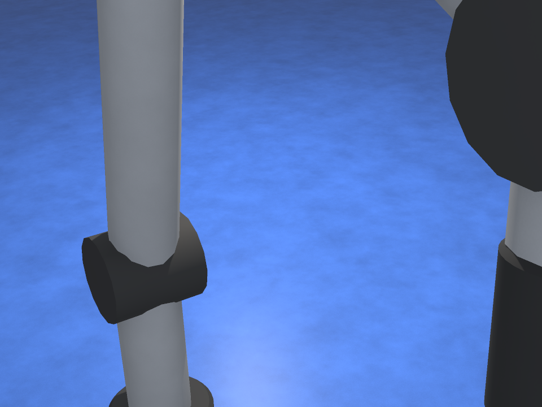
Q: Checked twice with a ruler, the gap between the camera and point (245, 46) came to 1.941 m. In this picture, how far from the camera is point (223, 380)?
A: 0.83 m
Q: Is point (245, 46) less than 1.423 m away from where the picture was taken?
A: No
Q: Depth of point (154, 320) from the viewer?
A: 0.675 m
